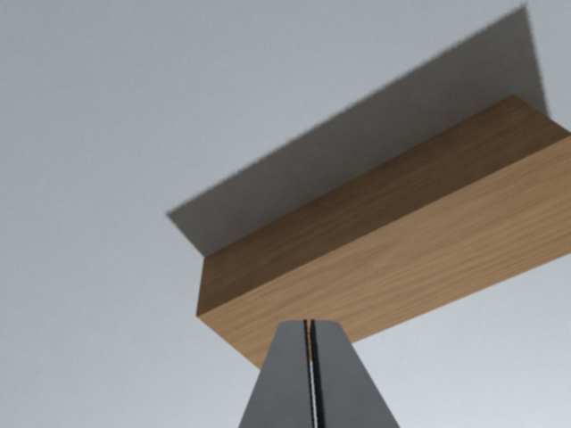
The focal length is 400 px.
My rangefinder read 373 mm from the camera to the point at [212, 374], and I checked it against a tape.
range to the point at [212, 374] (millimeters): 373
